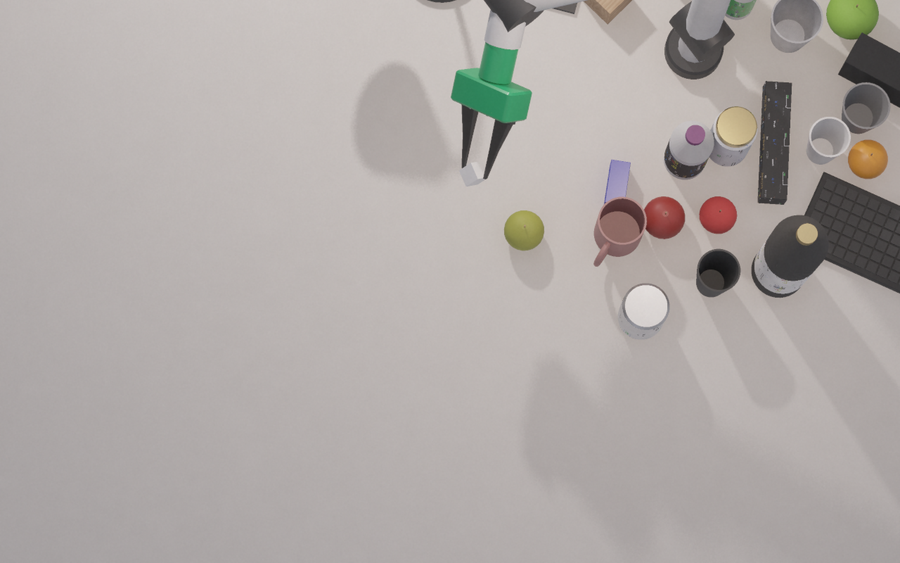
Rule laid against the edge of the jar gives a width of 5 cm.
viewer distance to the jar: 271 cm
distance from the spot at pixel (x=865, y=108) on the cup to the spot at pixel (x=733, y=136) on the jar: 21 cm
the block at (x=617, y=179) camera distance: 278 cm
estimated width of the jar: 5 cm
